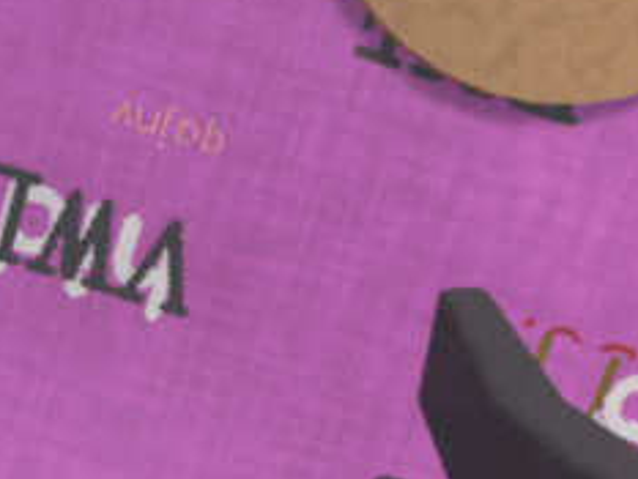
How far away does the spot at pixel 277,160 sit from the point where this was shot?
around 0.156 meters
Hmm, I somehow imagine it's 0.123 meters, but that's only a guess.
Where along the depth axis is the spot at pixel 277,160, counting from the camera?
around 0.156 meters
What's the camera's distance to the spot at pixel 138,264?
around 0.155 meters
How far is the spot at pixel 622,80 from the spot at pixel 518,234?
around 0.033 meters
